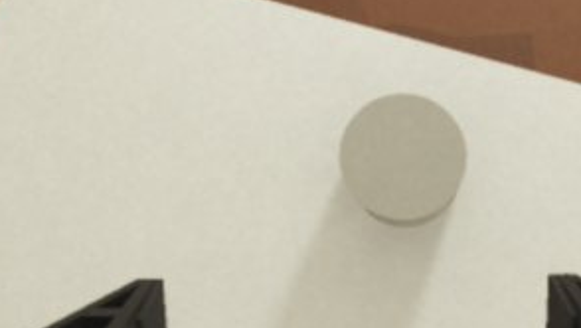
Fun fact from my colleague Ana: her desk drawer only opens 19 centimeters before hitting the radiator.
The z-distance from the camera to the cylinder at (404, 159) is 37.2 centimeters.
